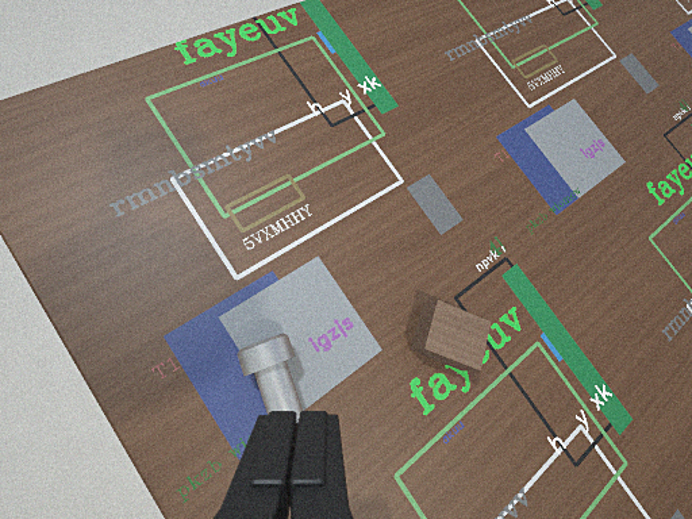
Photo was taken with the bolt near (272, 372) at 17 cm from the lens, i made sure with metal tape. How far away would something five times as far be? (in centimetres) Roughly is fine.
85 cm
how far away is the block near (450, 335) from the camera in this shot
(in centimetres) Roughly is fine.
About 20 cm
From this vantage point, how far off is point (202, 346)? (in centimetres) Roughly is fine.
About 19 cm
